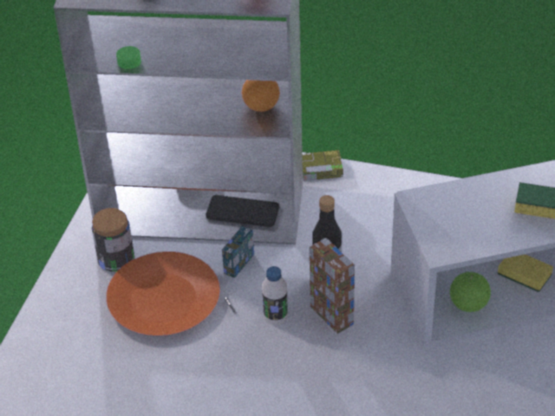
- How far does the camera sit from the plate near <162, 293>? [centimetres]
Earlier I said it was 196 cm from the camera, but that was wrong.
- 259 cm, roughly.
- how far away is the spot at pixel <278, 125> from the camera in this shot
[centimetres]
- The spot at pixel <278, 125> sits about 251 cm away.
